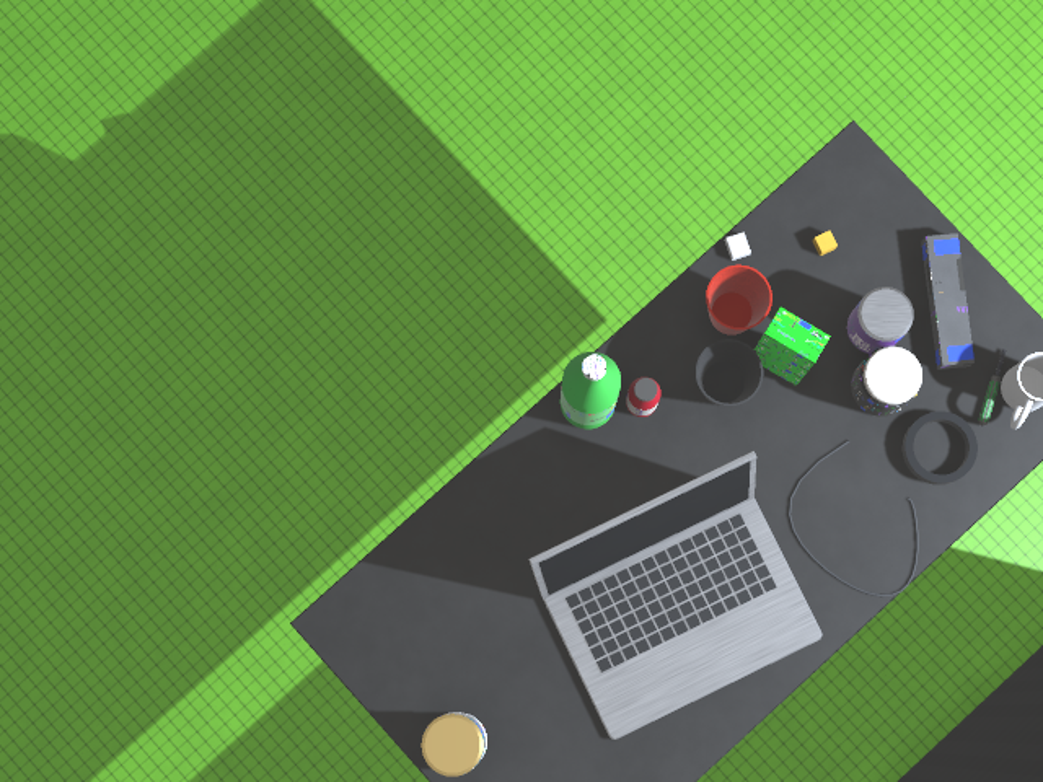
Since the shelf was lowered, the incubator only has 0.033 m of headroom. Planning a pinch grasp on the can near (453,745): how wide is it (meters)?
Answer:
0.07
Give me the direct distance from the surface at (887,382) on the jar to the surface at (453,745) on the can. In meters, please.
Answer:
0.77
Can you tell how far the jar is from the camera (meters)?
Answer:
2.9
